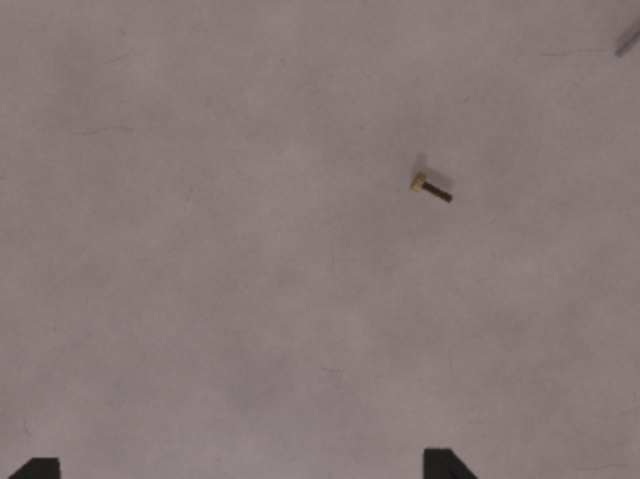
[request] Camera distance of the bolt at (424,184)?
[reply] around 347 millimetres
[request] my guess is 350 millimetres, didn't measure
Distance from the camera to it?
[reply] around 347 millimetres
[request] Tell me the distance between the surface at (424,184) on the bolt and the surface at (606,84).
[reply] around 96 millimetres
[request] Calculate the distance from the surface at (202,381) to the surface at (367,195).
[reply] around 126 millimetres
